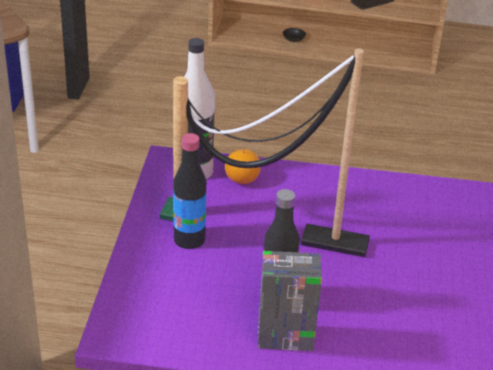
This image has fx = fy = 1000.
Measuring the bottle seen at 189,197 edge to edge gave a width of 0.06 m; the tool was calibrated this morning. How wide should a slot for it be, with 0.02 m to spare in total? 0.08 m
